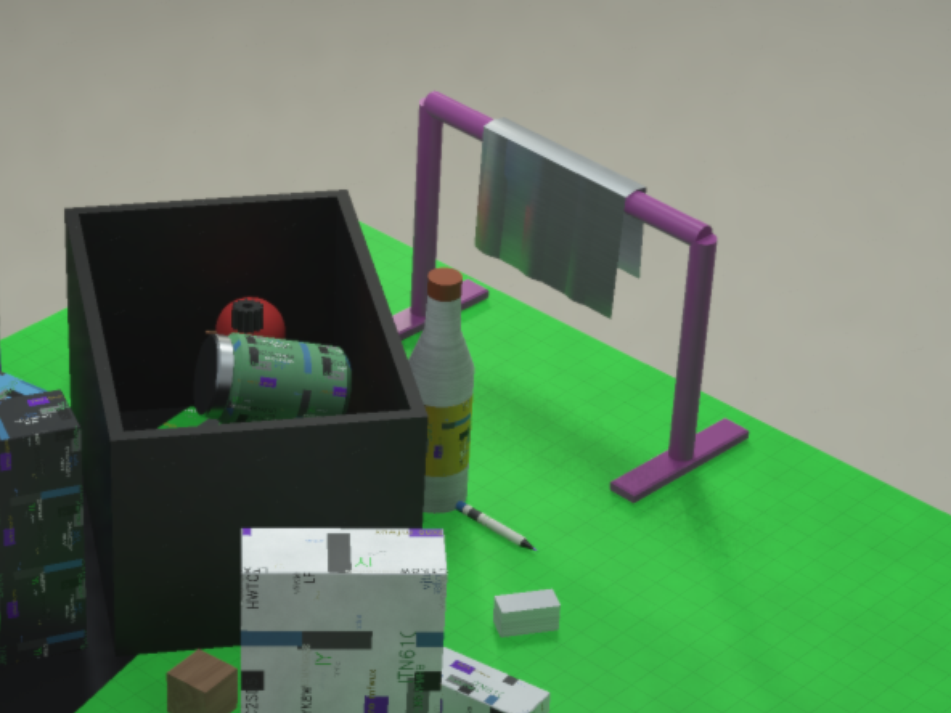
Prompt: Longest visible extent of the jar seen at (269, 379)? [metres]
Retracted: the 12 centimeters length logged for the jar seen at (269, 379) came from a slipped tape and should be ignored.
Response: Approximately 0.13 m

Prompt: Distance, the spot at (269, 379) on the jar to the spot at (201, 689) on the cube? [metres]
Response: Approximately 0.28 m

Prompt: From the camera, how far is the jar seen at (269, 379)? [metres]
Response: Approximately 2.56 m

